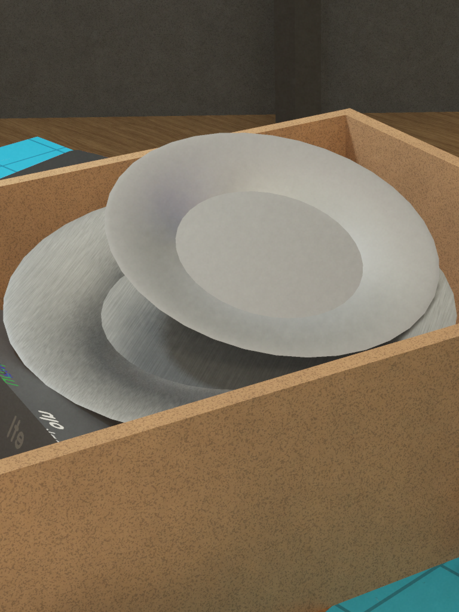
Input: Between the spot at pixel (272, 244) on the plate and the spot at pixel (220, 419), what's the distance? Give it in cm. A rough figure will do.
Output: 21
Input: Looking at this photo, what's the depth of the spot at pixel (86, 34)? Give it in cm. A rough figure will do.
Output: 331
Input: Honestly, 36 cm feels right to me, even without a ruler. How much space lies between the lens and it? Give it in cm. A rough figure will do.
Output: 331
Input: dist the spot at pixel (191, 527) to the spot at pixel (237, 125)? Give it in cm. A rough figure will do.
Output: 278
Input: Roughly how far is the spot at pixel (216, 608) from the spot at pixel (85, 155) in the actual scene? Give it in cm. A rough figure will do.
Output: 64
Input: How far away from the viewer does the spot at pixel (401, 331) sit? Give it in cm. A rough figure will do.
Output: 70
